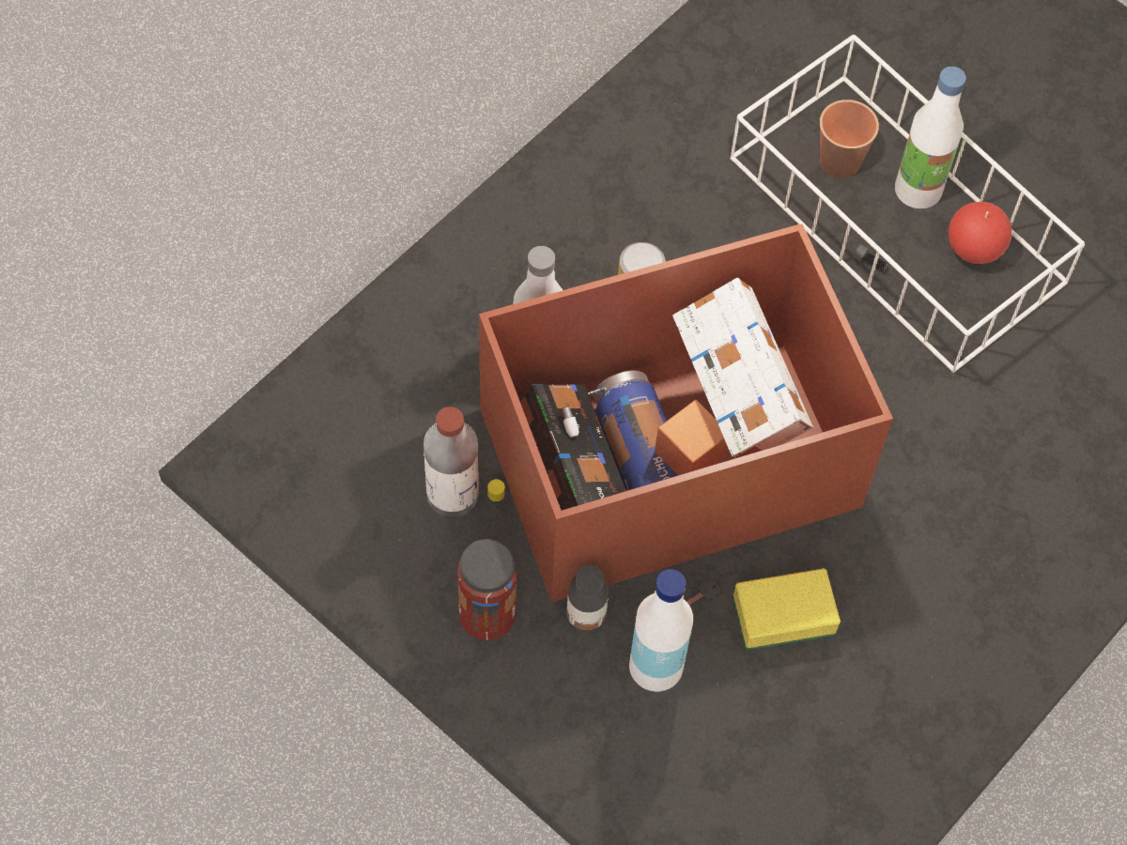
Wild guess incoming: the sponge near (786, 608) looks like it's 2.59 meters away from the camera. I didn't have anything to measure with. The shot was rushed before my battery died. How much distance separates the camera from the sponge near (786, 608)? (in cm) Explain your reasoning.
Real size: about 11.0 cm
Edge pixels: (738, 617), (834, 601)
Size in the image = sqrt((834 - 738)^2 + (617 - 601)^2) = 97 px
Focal length: about 2180 px
Distance = focal length * real size / size in the image = 2180 * 11.0 / 97 = 247.2 cm
